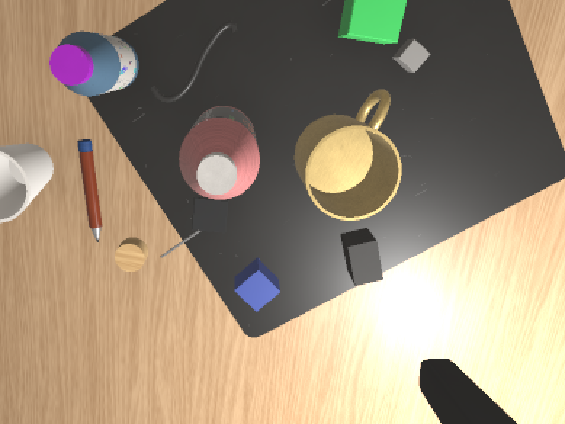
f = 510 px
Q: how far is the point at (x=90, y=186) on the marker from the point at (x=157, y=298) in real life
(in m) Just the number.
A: 0.157
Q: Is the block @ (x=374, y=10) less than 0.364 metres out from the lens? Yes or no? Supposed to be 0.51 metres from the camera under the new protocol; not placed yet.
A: No
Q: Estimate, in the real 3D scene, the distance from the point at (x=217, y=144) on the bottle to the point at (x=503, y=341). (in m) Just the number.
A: 0.478
